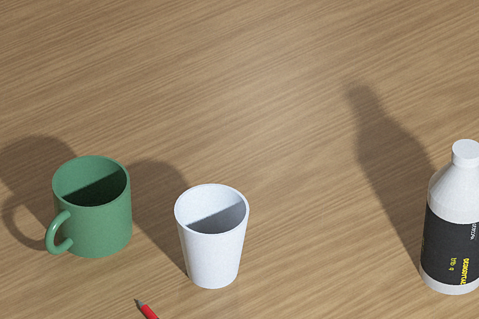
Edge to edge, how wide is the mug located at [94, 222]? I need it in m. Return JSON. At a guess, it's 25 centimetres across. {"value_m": 0.08}
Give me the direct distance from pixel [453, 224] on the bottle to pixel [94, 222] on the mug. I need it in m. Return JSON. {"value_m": 0.38}
